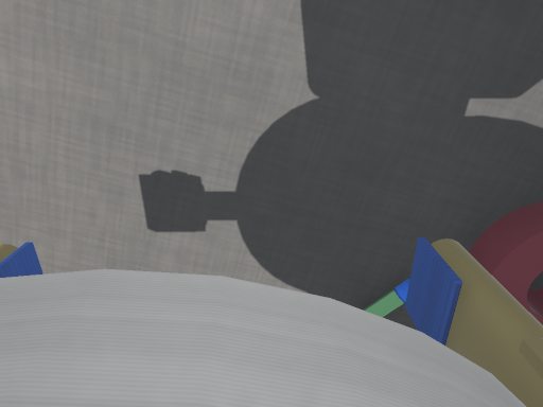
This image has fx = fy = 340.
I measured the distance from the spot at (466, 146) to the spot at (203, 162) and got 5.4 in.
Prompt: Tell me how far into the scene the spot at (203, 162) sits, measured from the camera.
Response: approximately 7.1 in

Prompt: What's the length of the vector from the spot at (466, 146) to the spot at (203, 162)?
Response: 5.4 in

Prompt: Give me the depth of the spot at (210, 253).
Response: approximately 8 in

